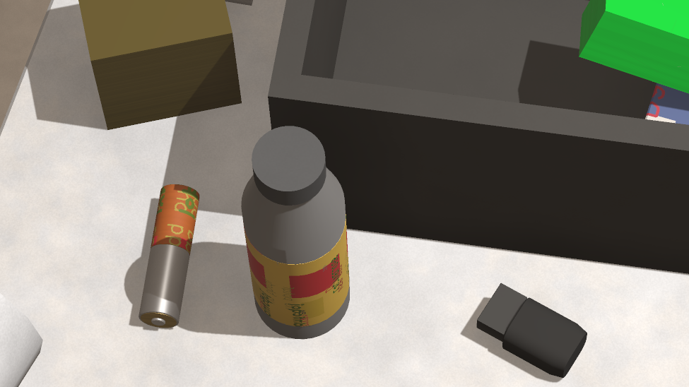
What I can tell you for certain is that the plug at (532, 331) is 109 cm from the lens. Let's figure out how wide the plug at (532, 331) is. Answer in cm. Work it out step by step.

Depth ≈ 109.0 cm (given)
Opposite edges: (517, 356), (545, 305)
Apparent size = √((545 - 517)² + (356 - 305)²) = 58 px
Focal length ≈ 2410 px
Real size = depth · apparent size / focal length = 109.0 · 58 / 2410 = 2.6 cm
